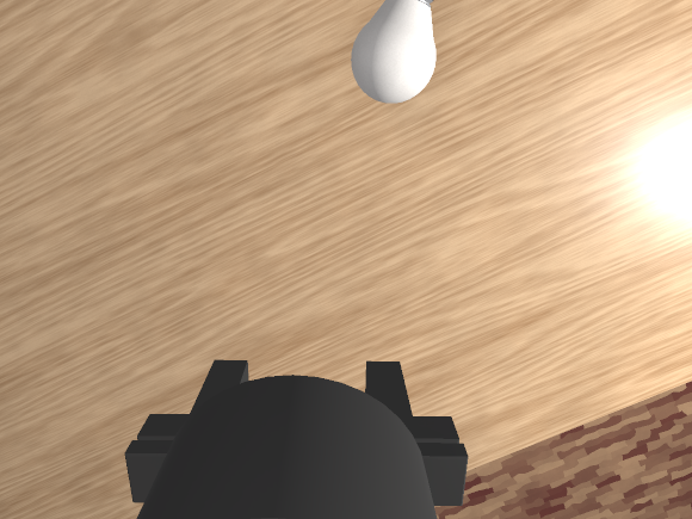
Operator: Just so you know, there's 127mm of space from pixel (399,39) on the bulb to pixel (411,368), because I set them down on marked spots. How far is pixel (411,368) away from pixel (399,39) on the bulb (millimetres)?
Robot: It comes to 127 mm.
